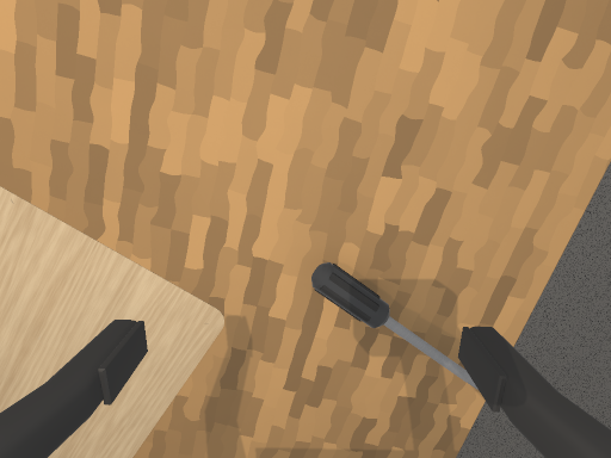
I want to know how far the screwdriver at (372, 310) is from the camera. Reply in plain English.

Measured from the camera, the screwdriver at (372, 310) is 19.1 cm away.

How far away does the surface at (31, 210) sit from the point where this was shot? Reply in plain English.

The camera sees the surface at (31, 210) at a depth of 19.1 cm.

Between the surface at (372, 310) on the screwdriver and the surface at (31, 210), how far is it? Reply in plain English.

The distance from the surface at (372, 310) on the screwdriver to the surface at (31, 210) is 18.9 cm.

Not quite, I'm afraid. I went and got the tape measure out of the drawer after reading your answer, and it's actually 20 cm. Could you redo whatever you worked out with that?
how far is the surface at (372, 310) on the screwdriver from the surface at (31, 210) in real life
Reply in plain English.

Straight-line distance, the surface at (372, 310) on the screwdriver to the surface at (31, 210): 20 cm.

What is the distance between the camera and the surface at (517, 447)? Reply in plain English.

The surface at (517, 447) sits 150.3 cm from the camera.

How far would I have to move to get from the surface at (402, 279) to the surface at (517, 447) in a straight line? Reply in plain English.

Measured in 3D, the distance from the surface at (402, 279) to the surface at (517, 447) is 176.7 cm.

